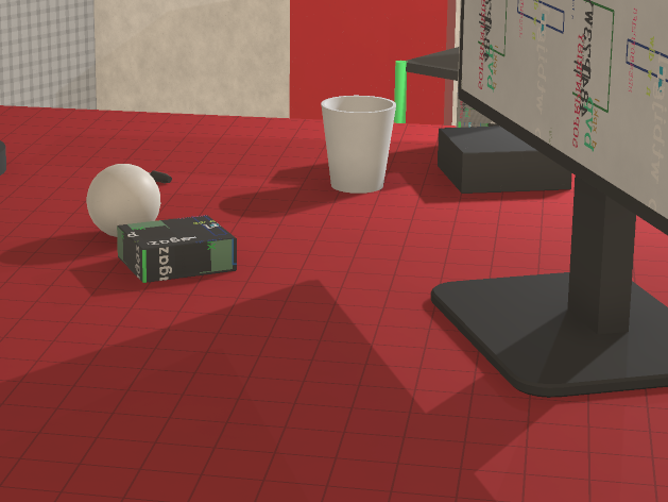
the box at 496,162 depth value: 161.9 cm
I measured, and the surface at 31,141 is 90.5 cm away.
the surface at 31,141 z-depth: 90.5 cm
